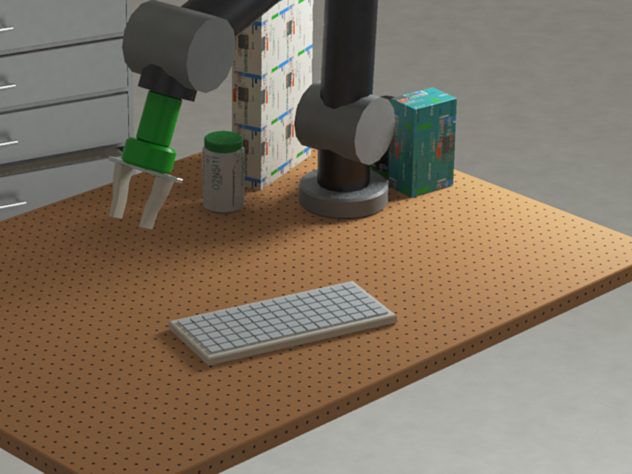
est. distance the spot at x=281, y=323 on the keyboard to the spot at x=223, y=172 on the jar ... 0.43 metres
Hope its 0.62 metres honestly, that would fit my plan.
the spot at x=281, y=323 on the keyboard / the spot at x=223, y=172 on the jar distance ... 0.43 metres
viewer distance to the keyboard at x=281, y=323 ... 3.39 metres
